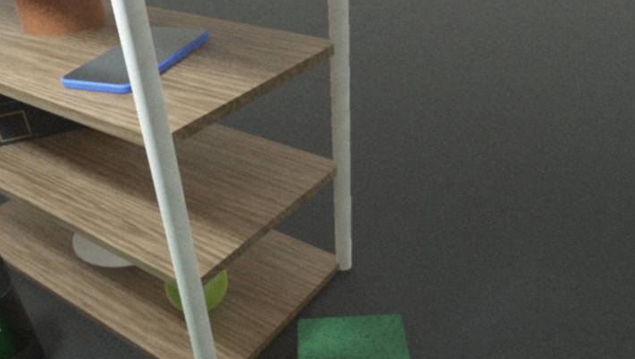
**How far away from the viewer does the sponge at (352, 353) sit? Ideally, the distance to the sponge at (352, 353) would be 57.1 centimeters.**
58.7 centimeters

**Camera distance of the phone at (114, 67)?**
52.4 centimeters

